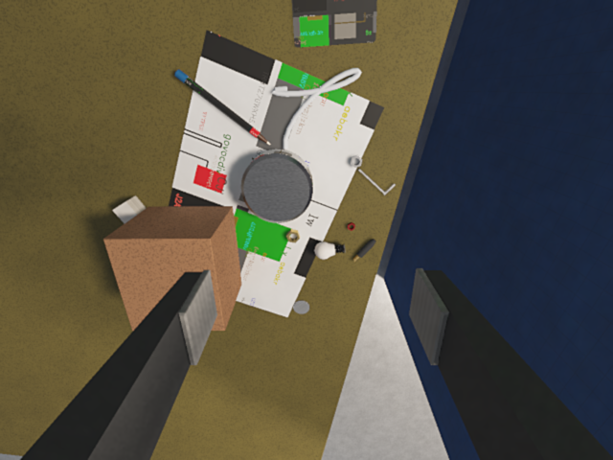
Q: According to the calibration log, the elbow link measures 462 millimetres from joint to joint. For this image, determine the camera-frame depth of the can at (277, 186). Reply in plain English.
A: Along the camera's viewing axis, the can at (277, 186) is 360 millimetres out.
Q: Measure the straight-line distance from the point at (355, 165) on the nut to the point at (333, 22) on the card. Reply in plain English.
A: A string stretched from the point at (355, 165) on the nut to the point at (333, 22) on the card would measure 150 millimetres.
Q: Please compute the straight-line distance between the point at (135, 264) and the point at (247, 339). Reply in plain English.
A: The vector from the point at (135, 264) to the point at (247, 339) has a length of 238 millimetres.
